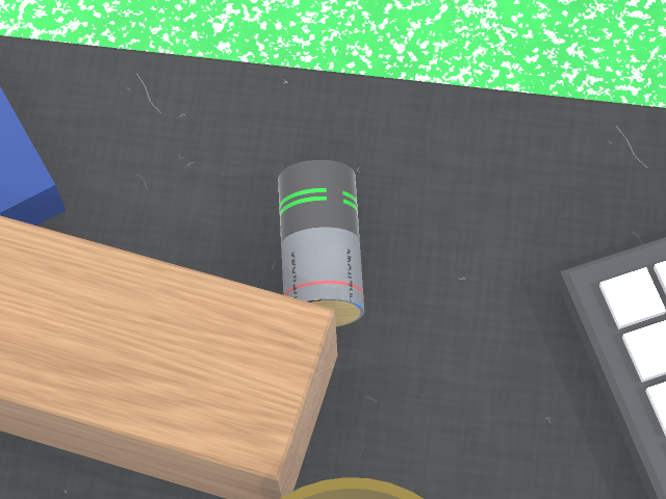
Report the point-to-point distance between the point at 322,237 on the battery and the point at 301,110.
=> roughly 6.6 cm
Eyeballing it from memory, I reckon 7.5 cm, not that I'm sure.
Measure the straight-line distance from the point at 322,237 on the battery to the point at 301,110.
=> roughly 6.6 cm
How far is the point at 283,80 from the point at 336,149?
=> roughly 3.3 cm
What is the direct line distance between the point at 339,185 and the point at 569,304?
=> roughly 8.5 cm
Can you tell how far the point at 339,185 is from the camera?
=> roughly 52.7 cm
